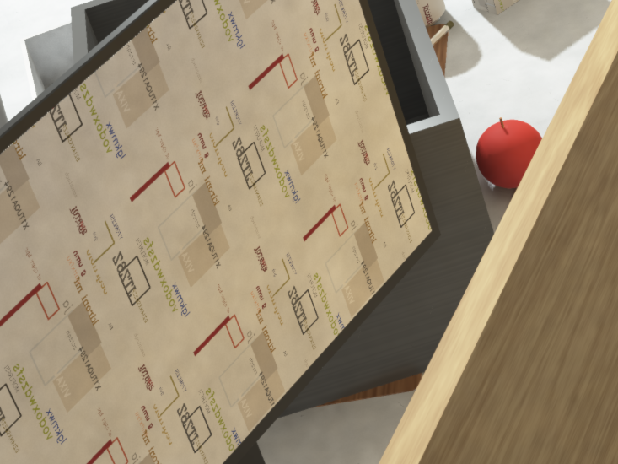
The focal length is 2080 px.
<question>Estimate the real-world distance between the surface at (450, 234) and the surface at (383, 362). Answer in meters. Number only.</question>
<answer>0.13</answer>
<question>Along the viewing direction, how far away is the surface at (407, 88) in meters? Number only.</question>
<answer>2</answer>
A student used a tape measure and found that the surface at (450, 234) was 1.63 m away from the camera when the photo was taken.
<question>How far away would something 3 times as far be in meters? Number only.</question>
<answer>4.89</answer>
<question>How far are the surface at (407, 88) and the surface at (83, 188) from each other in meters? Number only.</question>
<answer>0.75</answer>
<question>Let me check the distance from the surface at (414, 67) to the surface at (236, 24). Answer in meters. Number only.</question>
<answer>0.62</answer>
